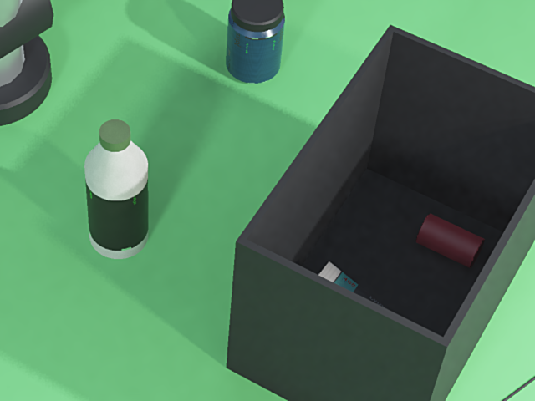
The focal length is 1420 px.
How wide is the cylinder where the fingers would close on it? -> 0.1ft
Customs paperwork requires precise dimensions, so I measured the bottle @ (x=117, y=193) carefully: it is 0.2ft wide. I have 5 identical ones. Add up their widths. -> 1ft
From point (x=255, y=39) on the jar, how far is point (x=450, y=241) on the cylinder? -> 1ft
